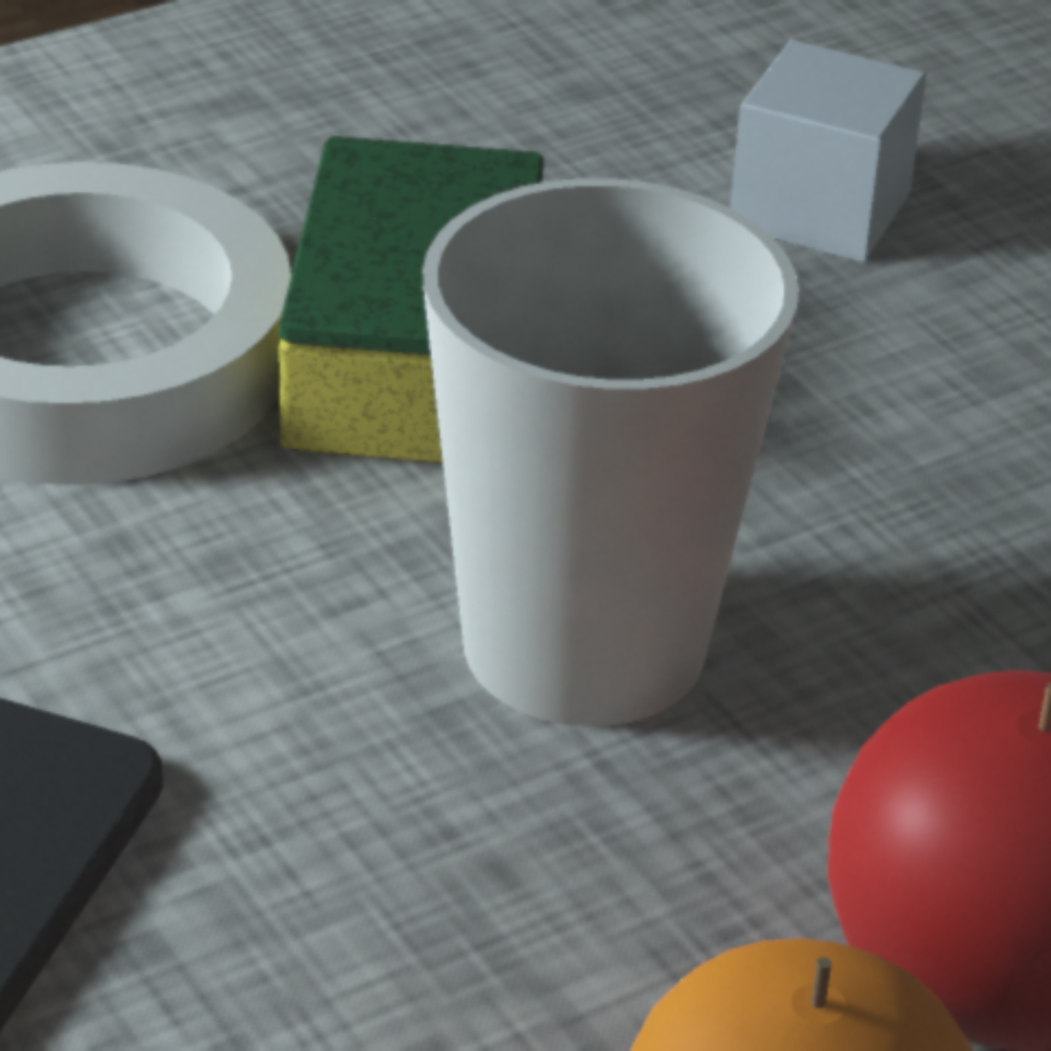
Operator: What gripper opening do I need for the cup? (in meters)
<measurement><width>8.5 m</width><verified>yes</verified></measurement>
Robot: It looks closer to 0.067 m, so I'd double-check that 8.5 m.
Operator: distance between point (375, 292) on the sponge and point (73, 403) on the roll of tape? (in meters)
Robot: 0.076 m
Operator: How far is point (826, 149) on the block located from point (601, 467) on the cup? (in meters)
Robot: 0.216 m
